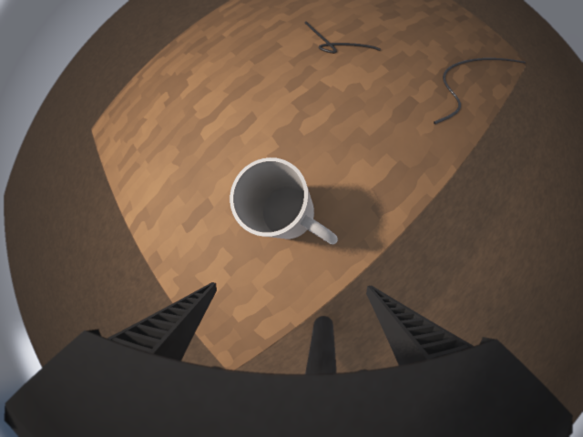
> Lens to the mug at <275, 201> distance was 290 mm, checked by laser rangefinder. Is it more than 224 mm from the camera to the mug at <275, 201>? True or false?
True
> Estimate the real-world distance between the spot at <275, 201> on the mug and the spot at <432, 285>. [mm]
972
